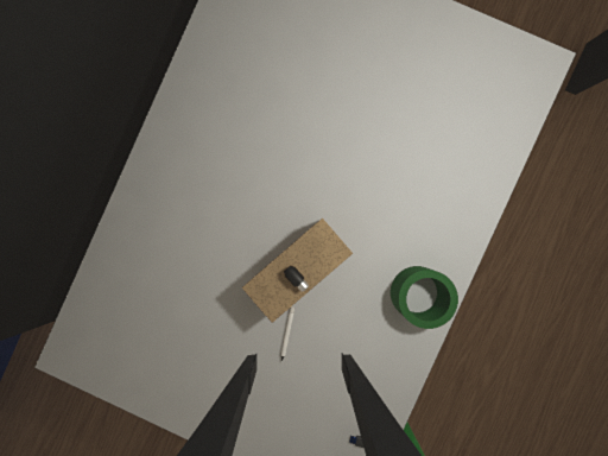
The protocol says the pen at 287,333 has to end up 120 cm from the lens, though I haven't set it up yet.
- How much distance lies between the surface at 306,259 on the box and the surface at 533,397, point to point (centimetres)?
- approx. 133.8 cm
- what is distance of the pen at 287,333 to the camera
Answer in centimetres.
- approx. 49.6 cm
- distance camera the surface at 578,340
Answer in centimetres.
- approx. 108.3 cm
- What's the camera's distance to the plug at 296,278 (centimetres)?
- approx. 40.1 cm
